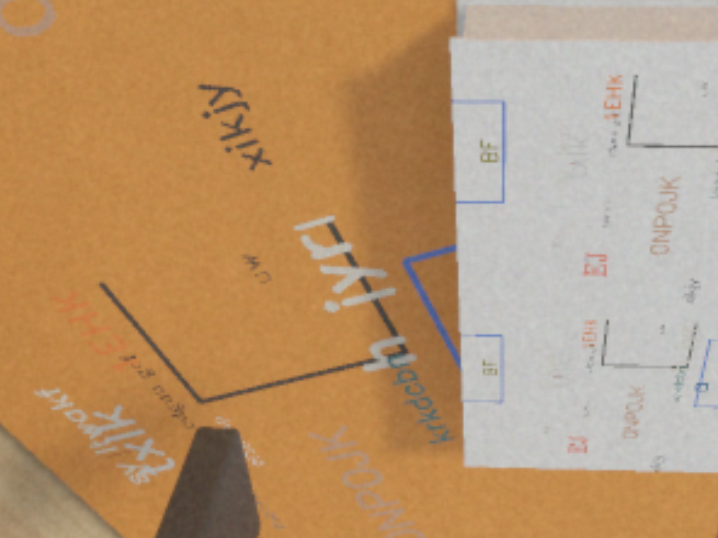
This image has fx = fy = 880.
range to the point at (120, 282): 23.5 cm
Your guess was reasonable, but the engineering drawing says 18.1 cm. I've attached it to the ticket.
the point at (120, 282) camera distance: 18.1 cm
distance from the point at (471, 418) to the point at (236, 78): 7.6 cm
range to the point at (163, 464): 21.7 cm
